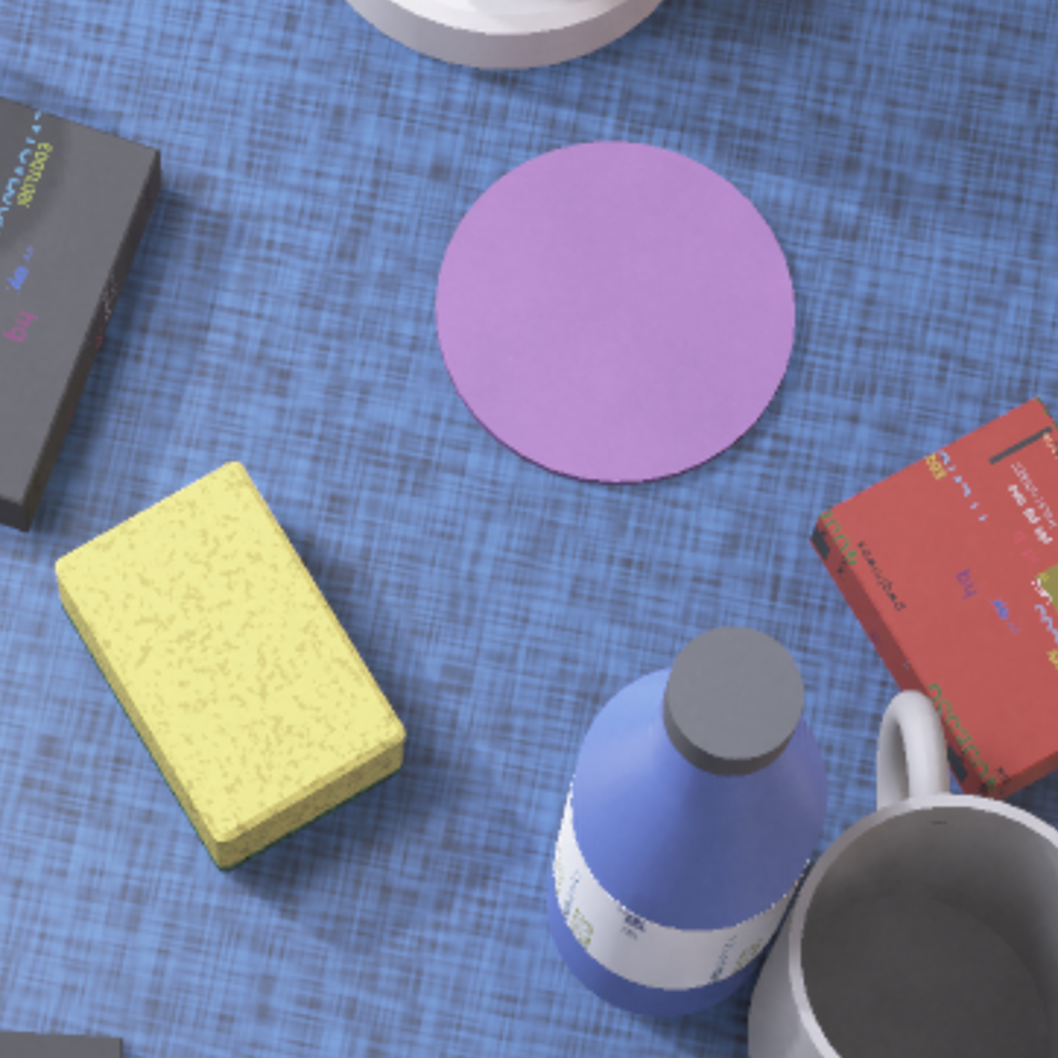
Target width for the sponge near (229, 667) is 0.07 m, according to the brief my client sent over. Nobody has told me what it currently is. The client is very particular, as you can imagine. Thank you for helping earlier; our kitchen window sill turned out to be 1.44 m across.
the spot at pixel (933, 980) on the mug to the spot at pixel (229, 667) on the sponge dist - 0.2 m
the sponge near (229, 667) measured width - 0.06 m
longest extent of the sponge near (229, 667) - 0.09 m
